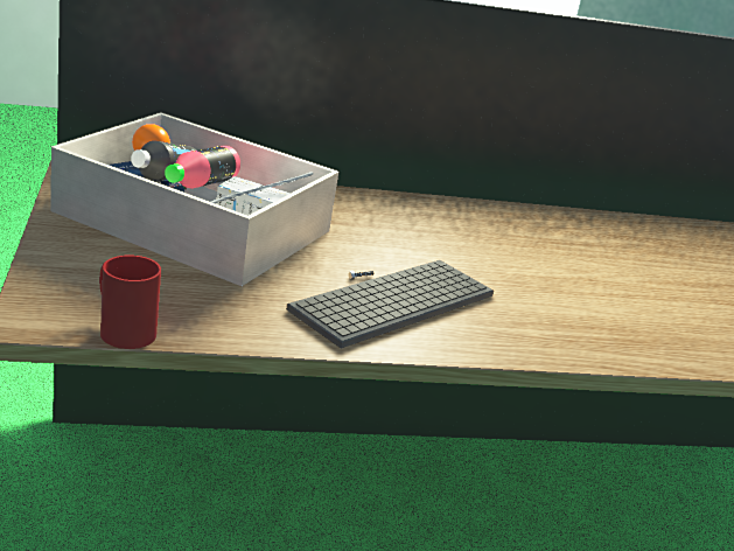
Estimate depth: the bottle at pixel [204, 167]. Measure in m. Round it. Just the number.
1.6
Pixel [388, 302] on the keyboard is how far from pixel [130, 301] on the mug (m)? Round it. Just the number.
0.4
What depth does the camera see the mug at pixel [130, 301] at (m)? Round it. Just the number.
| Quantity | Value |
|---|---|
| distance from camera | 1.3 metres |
1.3
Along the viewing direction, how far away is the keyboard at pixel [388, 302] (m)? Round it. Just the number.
1.5
